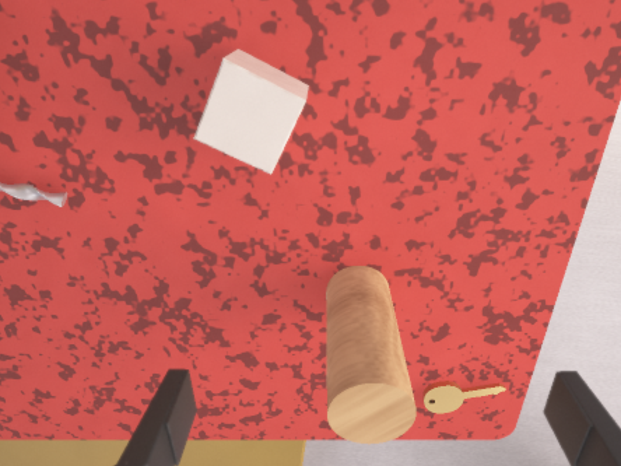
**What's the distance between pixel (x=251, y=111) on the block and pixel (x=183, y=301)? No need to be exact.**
12 centimetres

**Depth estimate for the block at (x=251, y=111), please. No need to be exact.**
15 centimetres

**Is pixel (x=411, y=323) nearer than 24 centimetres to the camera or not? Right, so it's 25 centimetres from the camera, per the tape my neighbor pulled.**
no

